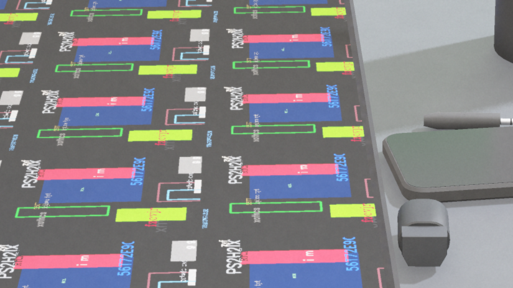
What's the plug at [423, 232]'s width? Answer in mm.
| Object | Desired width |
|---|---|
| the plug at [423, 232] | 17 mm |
23 mm

